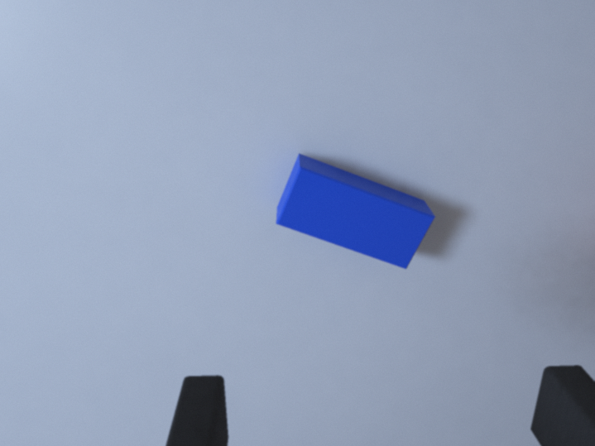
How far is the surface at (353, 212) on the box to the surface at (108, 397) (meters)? ~0.19 m
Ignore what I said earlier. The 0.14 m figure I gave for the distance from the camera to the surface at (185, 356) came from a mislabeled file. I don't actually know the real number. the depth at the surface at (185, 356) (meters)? ~0.27 m
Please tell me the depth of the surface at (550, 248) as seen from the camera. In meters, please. ~0.25 m
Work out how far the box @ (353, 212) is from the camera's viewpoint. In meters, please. ~0.22 m
